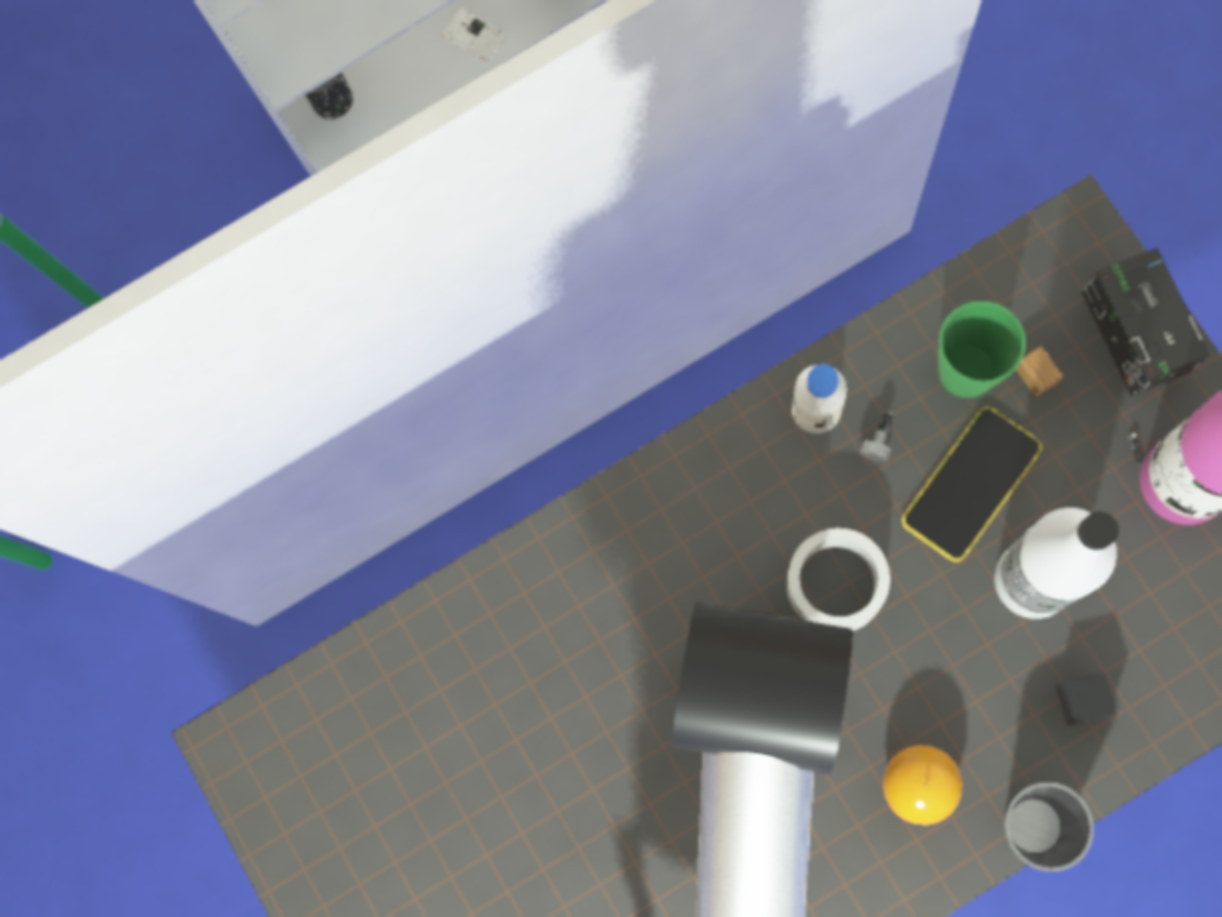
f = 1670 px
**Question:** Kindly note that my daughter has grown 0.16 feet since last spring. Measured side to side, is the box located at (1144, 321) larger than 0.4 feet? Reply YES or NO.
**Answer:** NO.

